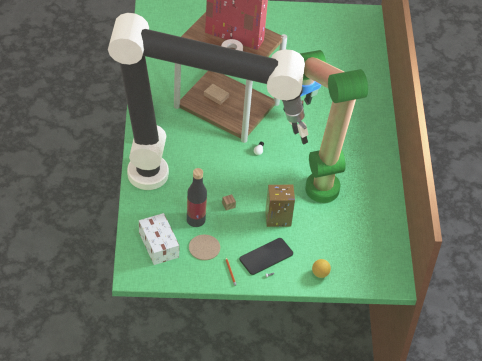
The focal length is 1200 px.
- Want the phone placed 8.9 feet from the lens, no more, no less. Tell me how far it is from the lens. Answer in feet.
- 12 feet
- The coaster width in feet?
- 0.3 feet
